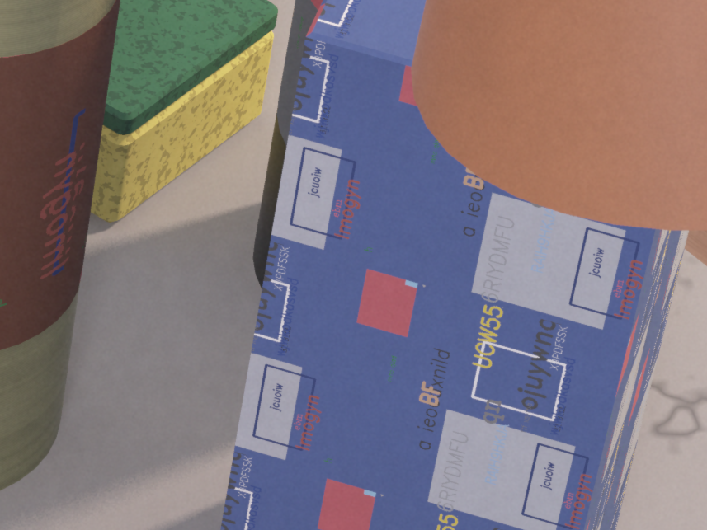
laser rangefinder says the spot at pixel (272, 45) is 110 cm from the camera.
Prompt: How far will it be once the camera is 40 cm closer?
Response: 70 cm

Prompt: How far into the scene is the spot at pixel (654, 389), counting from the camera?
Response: About 103.1 cm

